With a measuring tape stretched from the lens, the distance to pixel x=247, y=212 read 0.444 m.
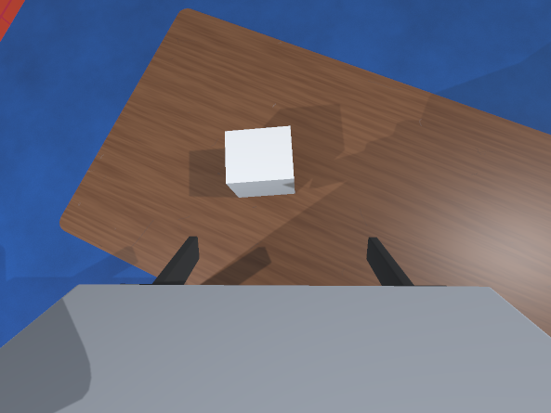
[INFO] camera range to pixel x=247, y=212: 0.444 m
